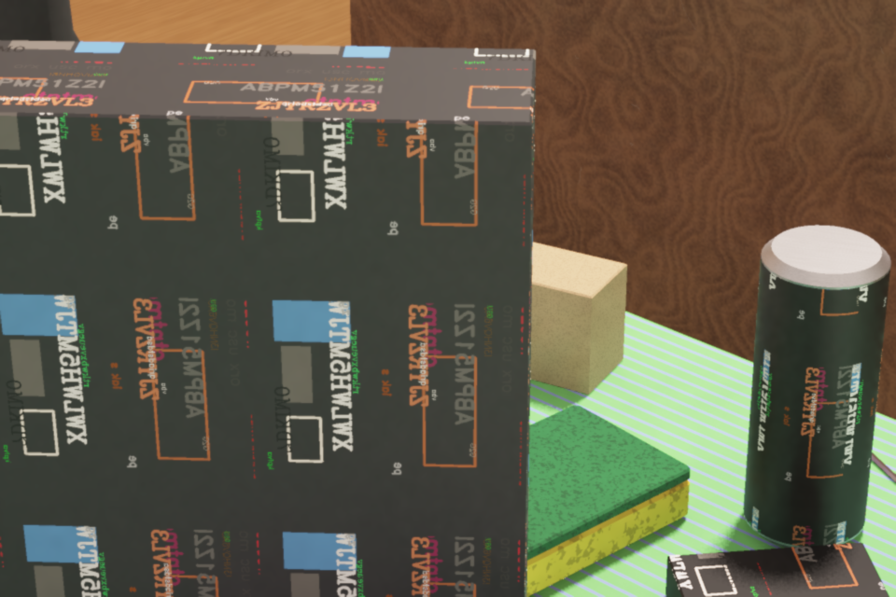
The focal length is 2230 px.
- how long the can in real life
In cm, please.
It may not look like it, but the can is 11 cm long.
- 11 cm
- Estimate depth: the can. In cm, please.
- about 73.4 cm
